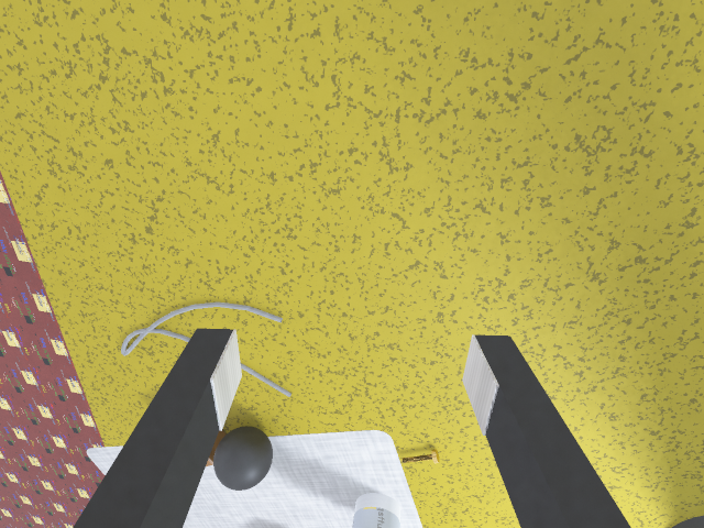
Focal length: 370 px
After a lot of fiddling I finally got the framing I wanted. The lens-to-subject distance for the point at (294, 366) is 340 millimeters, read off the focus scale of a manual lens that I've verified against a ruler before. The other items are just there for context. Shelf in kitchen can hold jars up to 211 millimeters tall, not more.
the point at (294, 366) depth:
340 millimeters
